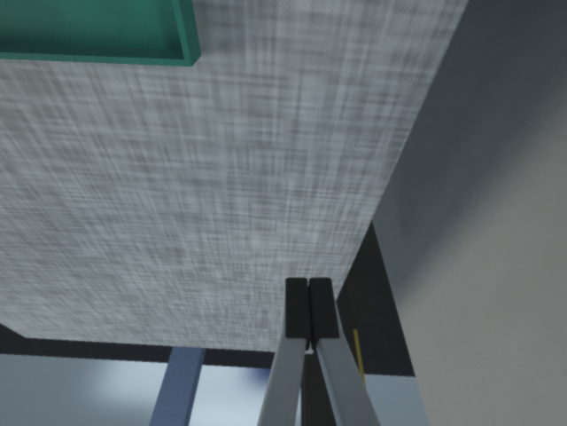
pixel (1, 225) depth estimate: 31 centimetres
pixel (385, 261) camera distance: 80 centimetres
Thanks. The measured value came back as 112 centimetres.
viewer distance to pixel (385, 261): 112 centimetres
